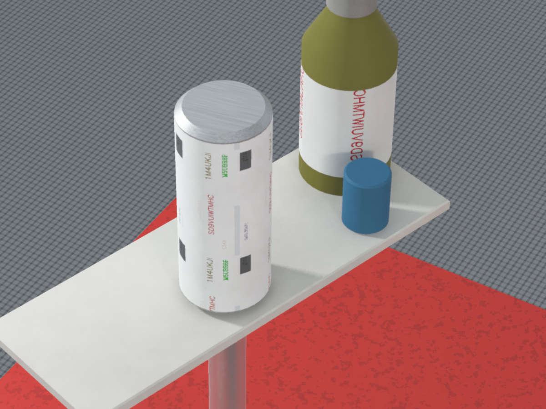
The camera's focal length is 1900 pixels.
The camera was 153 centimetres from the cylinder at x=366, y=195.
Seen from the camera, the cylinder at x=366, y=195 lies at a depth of 153 centimetres.
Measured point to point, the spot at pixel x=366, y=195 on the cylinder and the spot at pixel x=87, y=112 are 227.7 centimetres apart.
